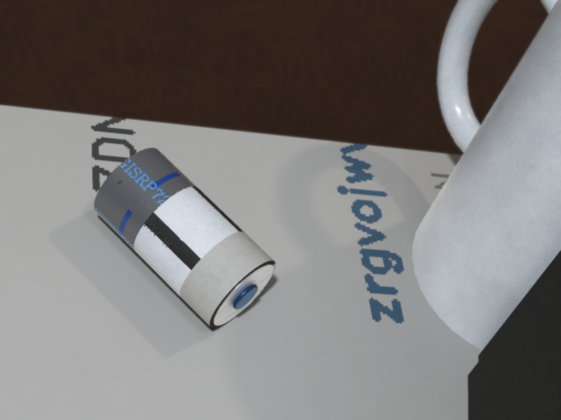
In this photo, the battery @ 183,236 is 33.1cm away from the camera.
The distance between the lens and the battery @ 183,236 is 33.1cm.
